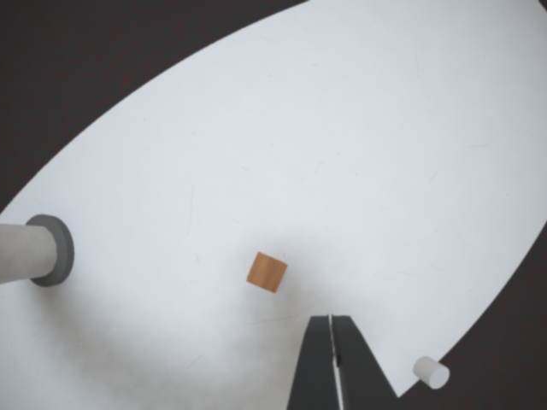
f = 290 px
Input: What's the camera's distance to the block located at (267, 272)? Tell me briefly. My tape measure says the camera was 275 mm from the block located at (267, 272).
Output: 275 mm from the camera.
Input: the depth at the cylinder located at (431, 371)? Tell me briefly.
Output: The depth is 266 mm.
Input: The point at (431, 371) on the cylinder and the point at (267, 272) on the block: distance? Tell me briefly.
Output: 232 mm
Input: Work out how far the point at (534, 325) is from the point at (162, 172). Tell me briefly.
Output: I get 1810 mm.
